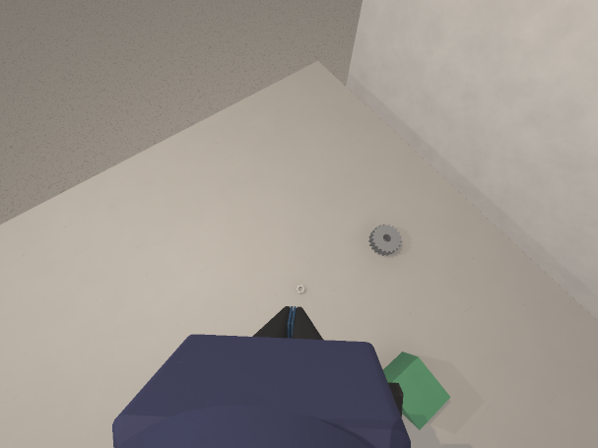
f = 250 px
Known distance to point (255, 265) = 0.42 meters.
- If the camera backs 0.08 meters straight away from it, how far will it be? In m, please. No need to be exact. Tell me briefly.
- It works out to 0.5 meters.
